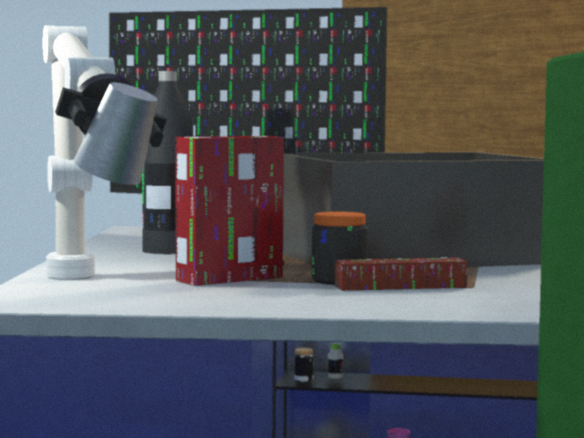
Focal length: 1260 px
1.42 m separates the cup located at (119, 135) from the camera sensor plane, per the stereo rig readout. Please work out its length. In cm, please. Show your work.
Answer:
Distance from the camera = 142.0 cm (as stated)
Opposite edges: (104, 179), (134, 88)
Size in pixels = √((134 − 104)² + (179 − 88)²) = 96 px
Real size = distance from the camera × size in pixels ÷ focal length = 142.0 × 96 ÷ 1260 = 10.8 cm
